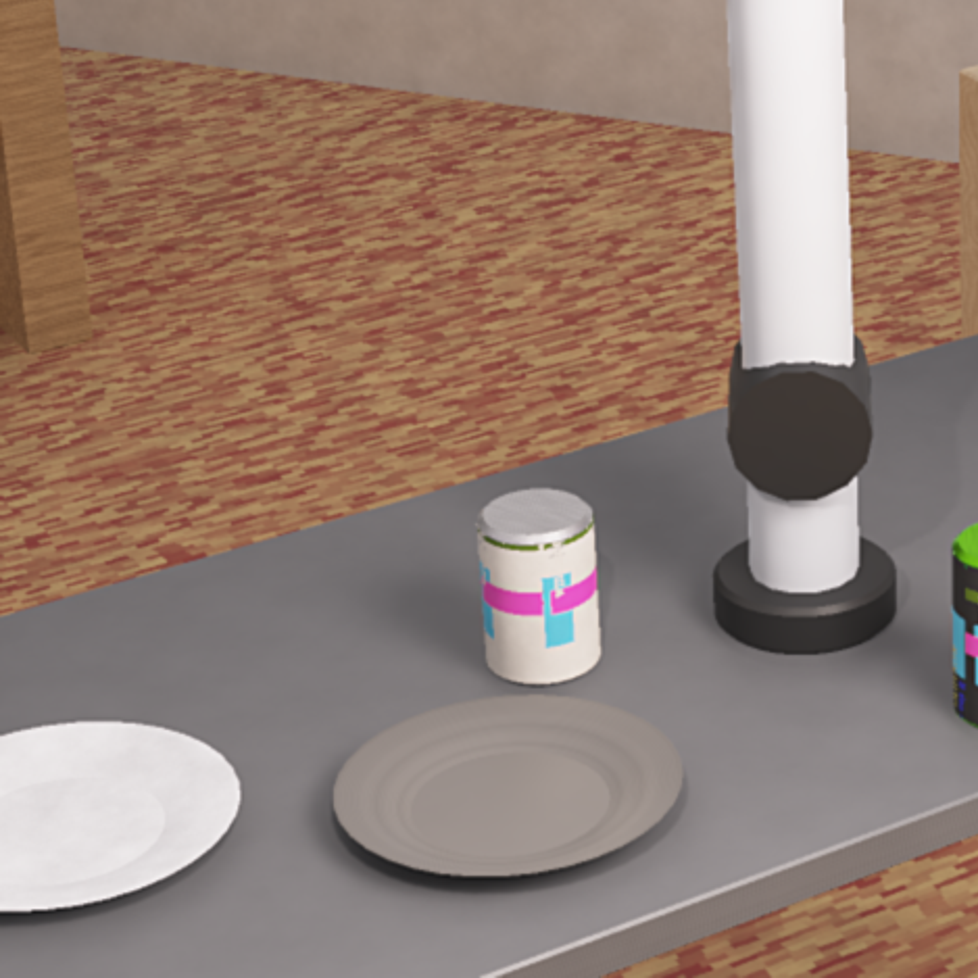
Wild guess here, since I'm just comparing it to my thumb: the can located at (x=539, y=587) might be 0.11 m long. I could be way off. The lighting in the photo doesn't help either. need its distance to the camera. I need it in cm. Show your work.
Actual span ≈ 12.5 cm
Edge pixels: (533, 490), (544, 683)
Span in pixels = sqrt((544 - 533)^2 + (683 - 490)^2) = 193 px
Focal length ≈ 3580 px
Distance = focal length * actual span / span in pixels = 3580 * 12.5 / 193 = 231.9 cm
